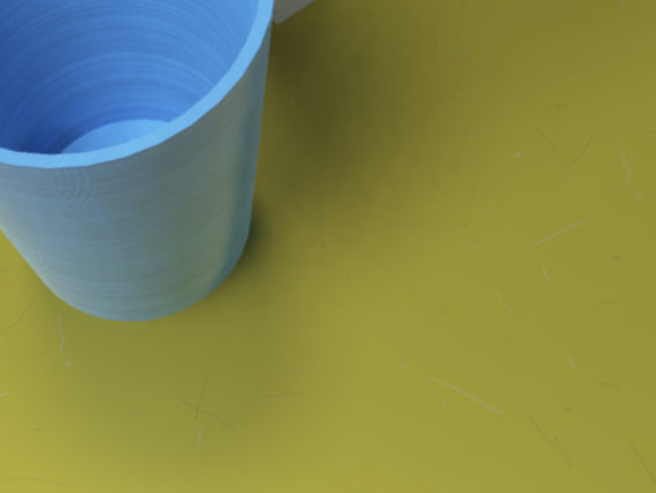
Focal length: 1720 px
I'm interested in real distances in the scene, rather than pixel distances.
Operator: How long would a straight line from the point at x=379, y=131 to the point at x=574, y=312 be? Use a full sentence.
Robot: From the point at x=379, y=131 to the point at x=574, y=312 it is 7.3 centimetres.
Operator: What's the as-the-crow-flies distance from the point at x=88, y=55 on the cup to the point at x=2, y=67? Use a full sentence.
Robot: The distance from the point at x=88, y=55 on the cup to the point at x=2, y=67 is 2.6 centimetres.
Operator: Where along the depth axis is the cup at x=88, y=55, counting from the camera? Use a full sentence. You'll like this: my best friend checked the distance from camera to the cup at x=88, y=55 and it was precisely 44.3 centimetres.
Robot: Seen from the camera, the cup at x=88, y=55 lies at a depth of 44.3 centimetres.
